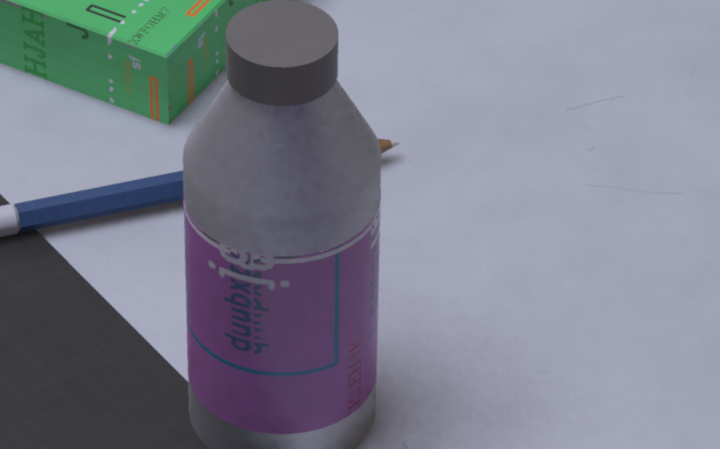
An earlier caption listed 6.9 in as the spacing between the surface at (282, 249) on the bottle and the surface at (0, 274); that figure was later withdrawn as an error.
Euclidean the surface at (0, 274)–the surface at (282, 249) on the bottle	5.8 in
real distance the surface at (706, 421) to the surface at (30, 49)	10.3 in
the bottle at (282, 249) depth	37.6 in
